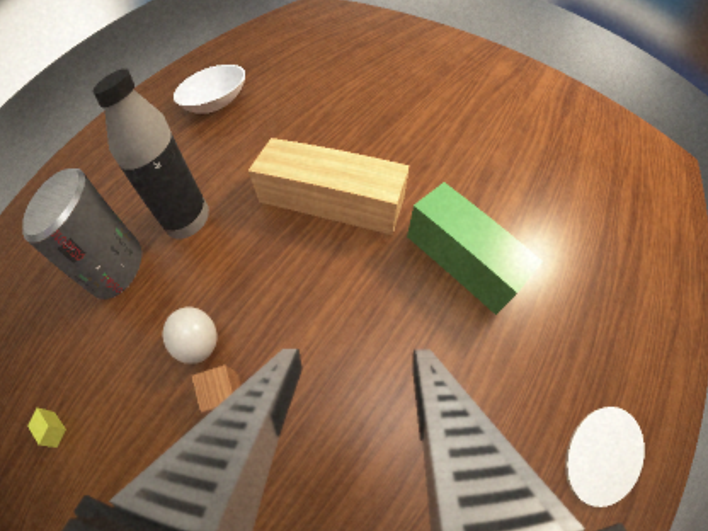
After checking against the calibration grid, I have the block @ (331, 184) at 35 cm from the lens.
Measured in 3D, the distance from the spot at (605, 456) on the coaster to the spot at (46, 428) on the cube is 60 cm.
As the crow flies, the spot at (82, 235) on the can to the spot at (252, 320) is 20 cm.
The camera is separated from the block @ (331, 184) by 35 cm.
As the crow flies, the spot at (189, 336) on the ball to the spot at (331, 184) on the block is 20 cm.
